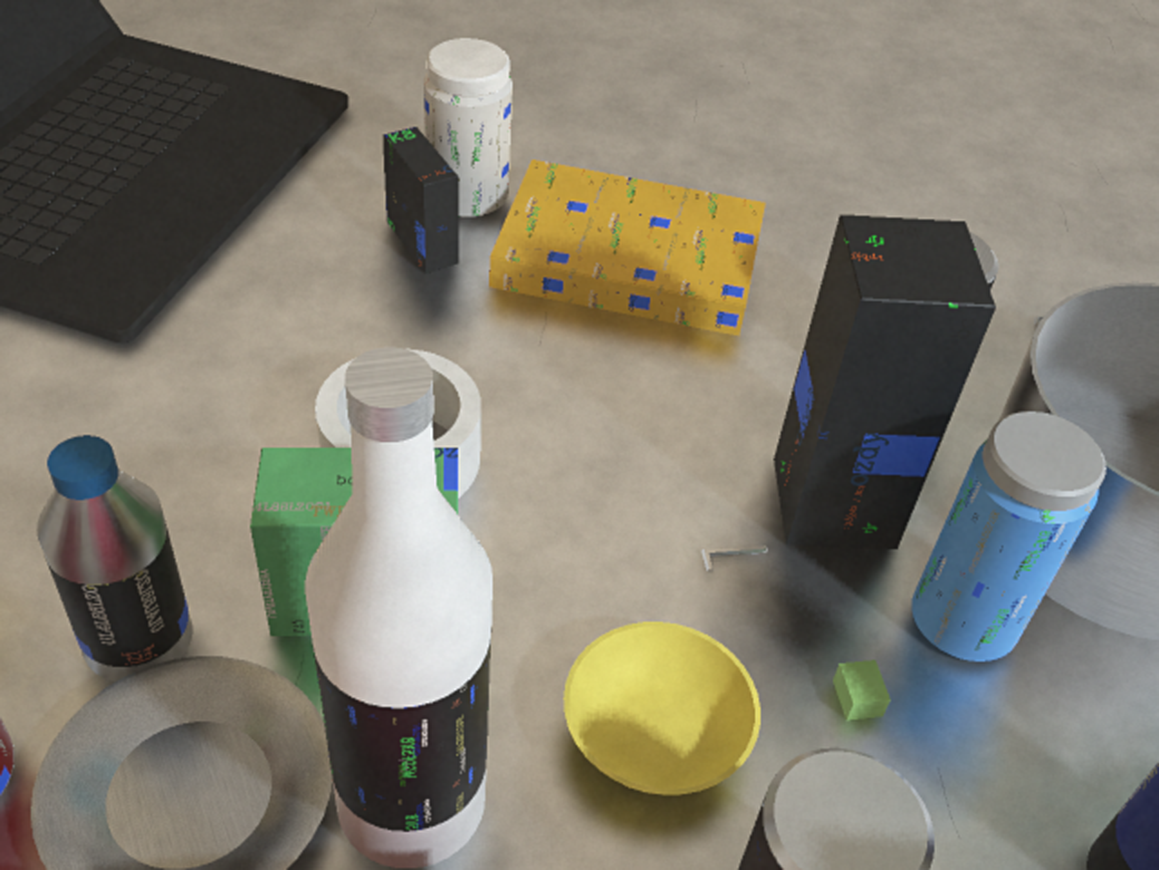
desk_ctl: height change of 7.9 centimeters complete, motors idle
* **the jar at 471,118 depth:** 91.8 centimeters
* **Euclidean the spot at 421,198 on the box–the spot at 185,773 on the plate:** 43.2 centimeters
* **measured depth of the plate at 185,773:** 64.4 centimeters
